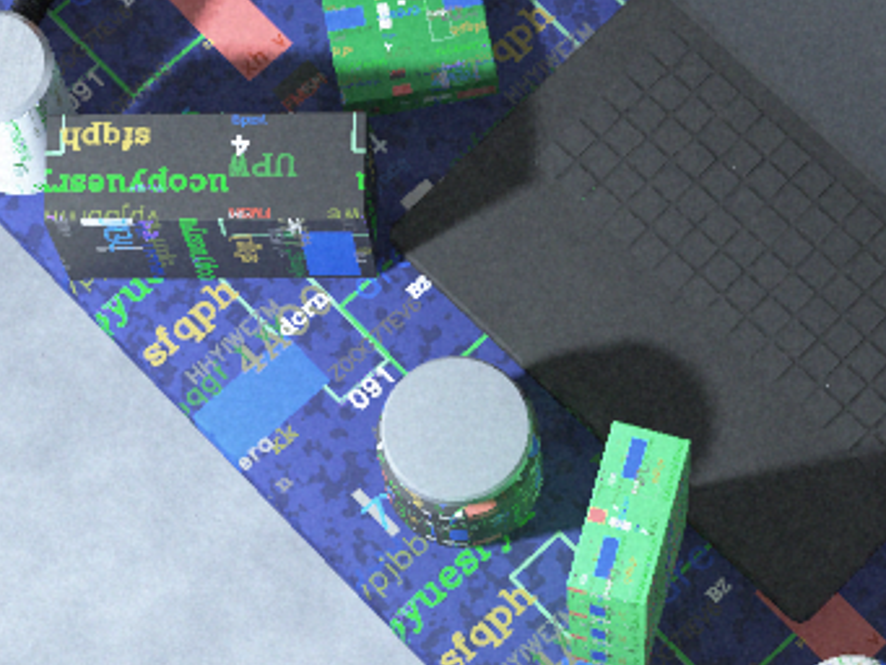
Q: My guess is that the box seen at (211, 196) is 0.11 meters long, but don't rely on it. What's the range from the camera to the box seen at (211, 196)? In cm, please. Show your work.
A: Real span ≈ 17.6 cm
Endpoints: (45, 198), (375, 194)
Apparent span = sqrt((375 - 45)^2 + (198 - 194)^2) = 330 px
Focal length ≈ 3770 px
Distance from the camera = focal length * real span / apparent span = 3770 * 17.6 / 330 = 201.1 cm
